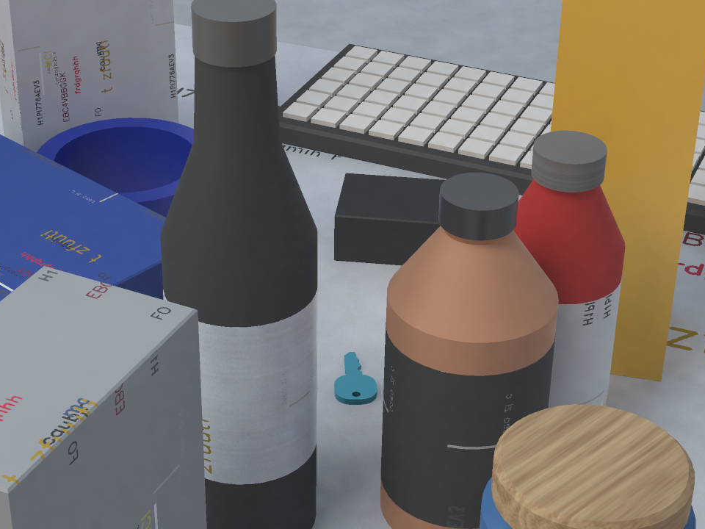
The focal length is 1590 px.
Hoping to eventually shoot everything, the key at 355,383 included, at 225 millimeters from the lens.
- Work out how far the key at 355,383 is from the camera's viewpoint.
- 756 millimeters
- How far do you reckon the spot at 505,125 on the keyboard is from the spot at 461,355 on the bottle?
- 377 millimeters
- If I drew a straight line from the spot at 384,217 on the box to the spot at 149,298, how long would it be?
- 327 millimeters
